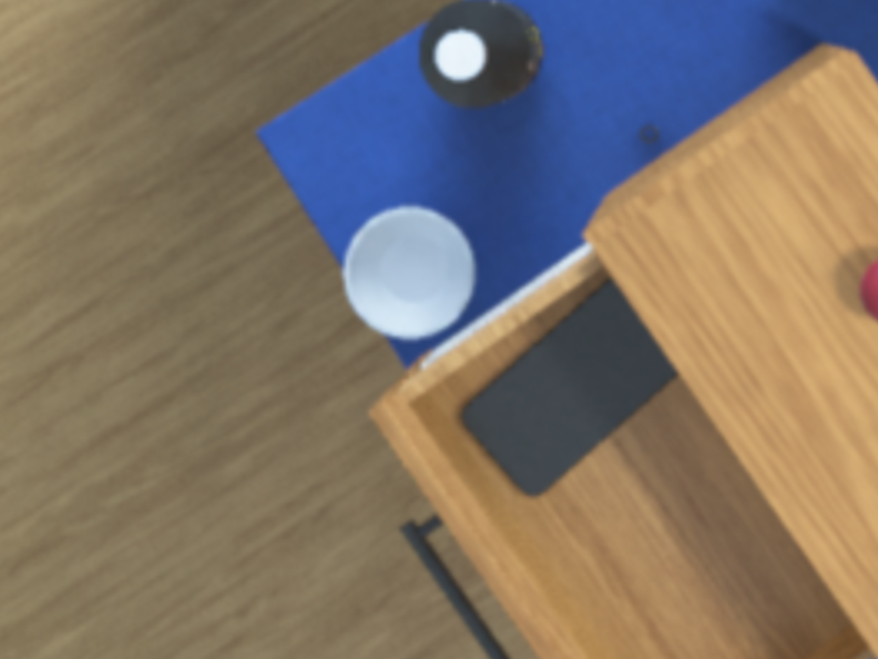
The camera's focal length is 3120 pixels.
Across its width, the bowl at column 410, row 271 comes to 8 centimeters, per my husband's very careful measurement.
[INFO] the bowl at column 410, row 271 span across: 8 centimeters
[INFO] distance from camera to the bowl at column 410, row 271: 199 centimeters
